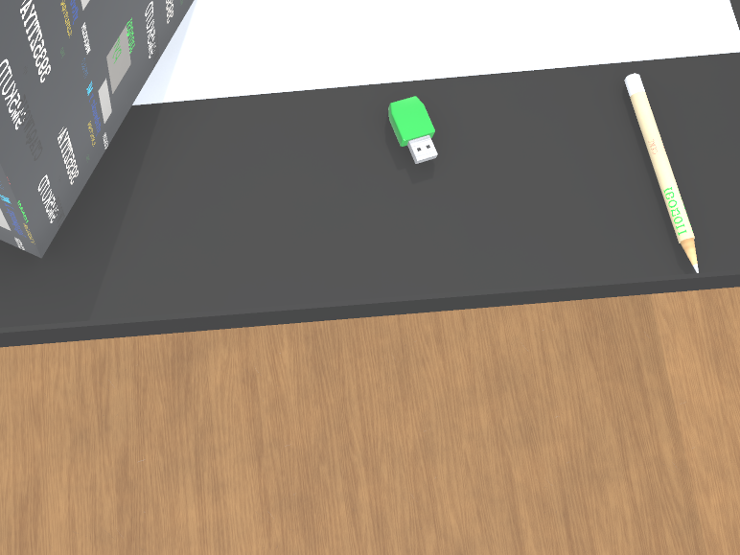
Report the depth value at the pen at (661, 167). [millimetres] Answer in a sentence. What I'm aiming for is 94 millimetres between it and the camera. The distance from the camera to the pen at (661, 167) is 545 millimetres.
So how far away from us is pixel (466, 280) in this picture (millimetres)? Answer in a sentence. The distance between the lens and pixel (466, 280) is 516 millimetres.
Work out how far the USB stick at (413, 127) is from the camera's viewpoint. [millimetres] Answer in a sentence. The USB stick at (413, 127) has a depth from the camera of 528 millimetres.
